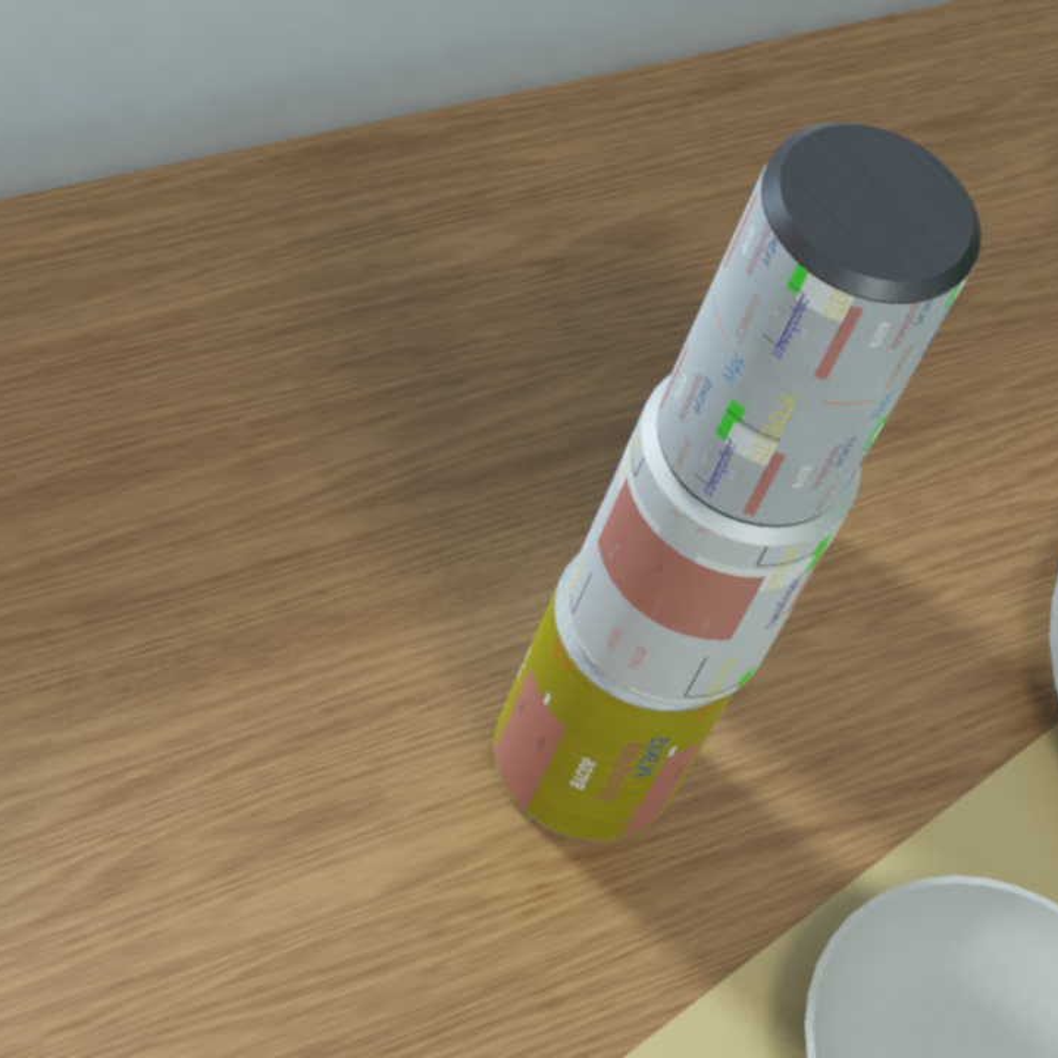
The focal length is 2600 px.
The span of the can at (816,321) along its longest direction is 13 centimetres.
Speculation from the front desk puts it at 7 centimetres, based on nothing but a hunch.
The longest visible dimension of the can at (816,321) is 13 centimetres.
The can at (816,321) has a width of 6 centimetres.
